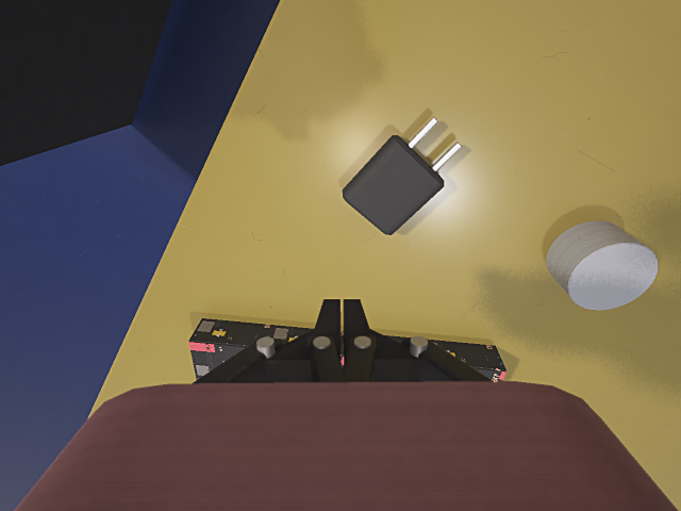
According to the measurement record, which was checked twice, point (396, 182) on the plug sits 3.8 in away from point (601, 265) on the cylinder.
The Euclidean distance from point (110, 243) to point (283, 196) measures 31.1 in.
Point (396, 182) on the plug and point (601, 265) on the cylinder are 3.8 in apart.
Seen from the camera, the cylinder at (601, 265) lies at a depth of 5.9 in.
